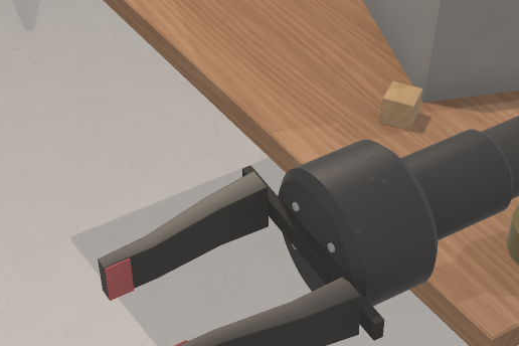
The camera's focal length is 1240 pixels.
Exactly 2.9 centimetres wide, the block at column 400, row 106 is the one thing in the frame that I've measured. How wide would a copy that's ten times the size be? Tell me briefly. It works out to 29 centimetres.
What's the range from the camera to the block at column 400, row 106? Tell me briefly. The distance between the lens and the block at column 400, row 106 is 95.9 centimetres.
